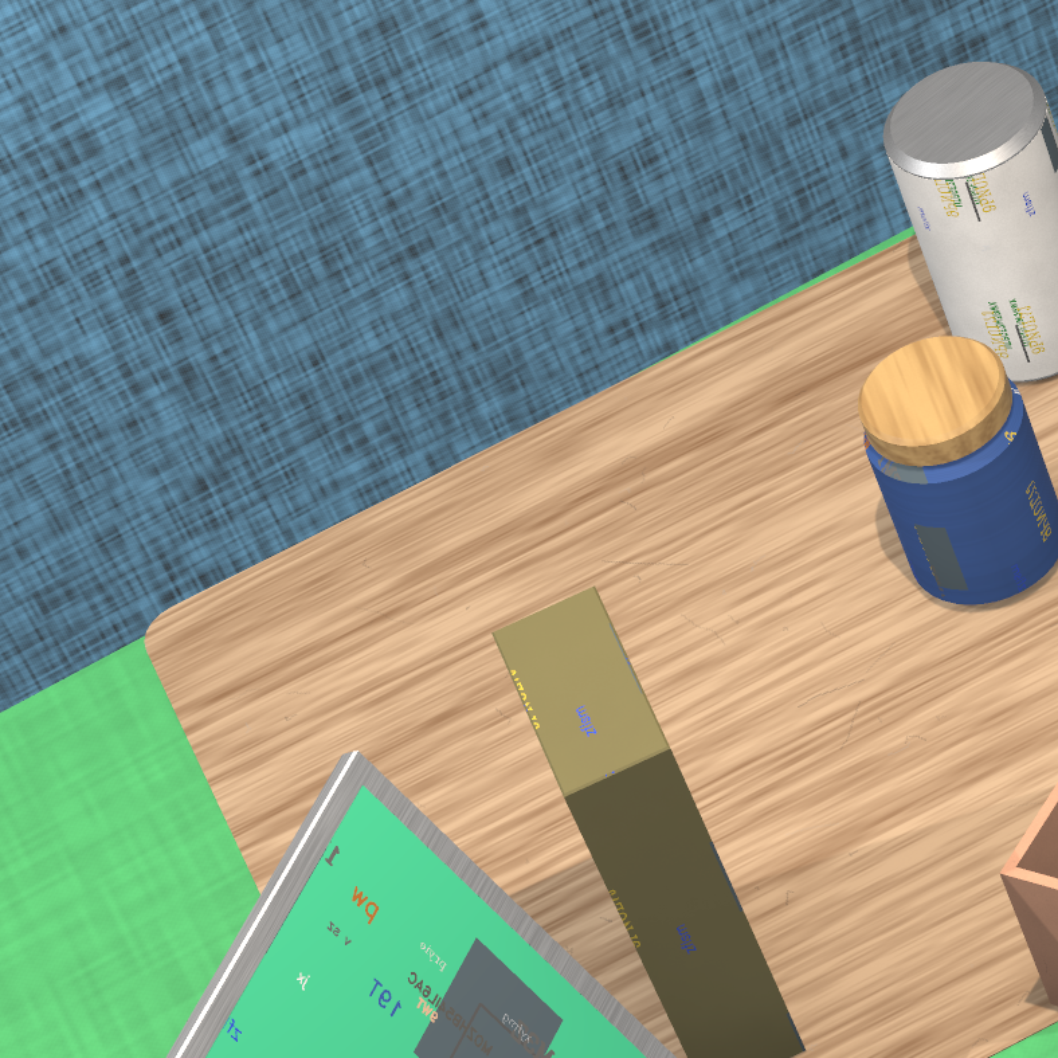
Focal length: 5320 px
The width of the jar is 0.06m.
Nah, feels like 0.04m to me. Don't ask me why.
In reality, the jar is 0.06m wide.
